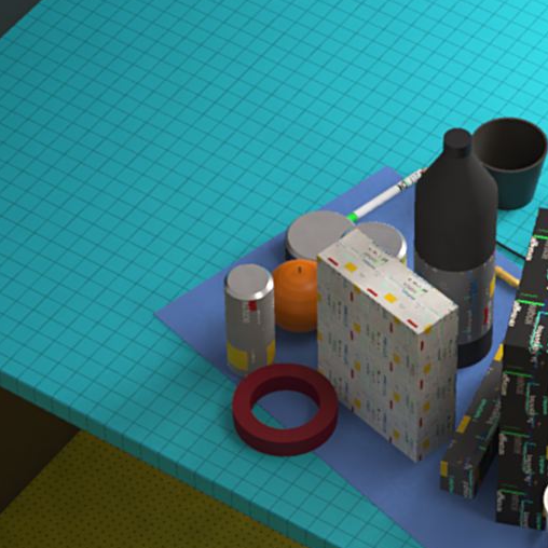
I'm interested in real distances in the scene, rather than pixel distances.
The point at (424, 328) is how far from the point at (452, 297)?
0.16 metres
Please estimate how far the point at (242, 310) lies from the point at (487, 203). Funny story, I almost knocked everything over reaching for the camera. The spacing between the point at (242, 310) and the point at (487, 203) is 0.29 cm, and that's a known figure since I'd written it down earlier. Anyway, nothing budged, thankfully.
0.29 cm can't be right. It looks like about 0.29 metres.
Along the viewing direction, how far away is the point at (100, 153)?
3.96 metres
